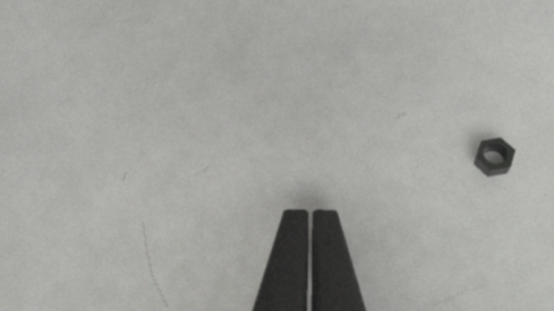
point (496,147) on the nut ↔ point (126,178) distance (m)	0.12
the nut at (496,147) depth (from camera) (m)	0.13
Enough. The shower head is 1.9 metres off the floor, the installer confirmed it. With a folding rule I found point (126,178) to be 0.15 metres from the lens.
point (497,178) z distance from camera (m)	0.12
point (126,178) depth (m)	0.15
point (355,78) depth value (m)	0.15
